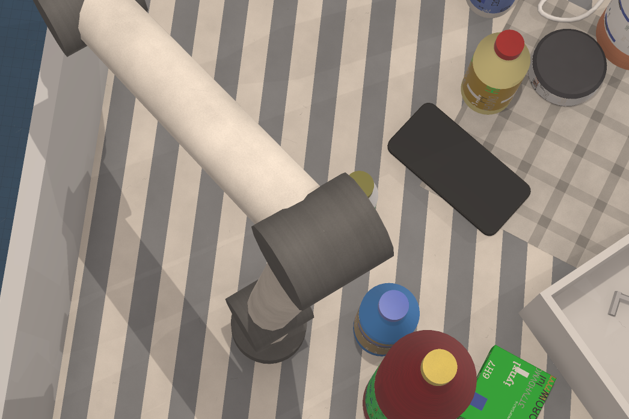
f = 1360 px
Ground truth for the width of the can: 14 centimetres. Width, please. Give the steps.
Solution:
Actual size = 14.0 cm (from the question)
No estimate is needed, so the answer is 14.0 cm.
